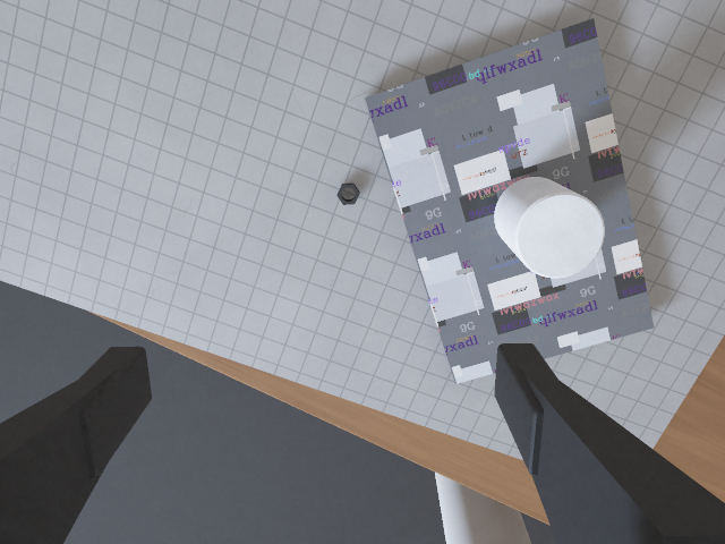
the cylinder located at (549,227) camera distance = 304mm
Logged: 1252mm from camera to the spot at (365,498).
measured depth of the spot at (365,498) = 1252mm
